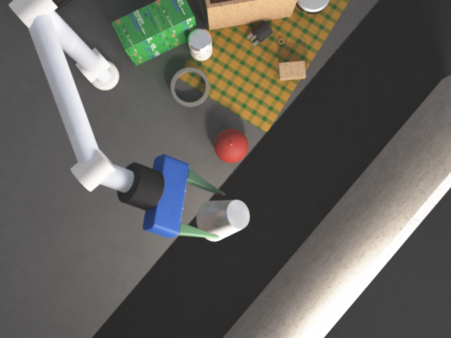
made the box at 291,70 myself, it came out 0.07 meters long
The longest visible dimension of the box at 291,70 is 0.07 meters.
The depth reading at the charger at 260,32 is 1.98 meters.
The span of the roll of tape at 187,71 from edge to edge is 0.1 meters.
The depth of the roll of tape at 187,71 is 1.99 meters.
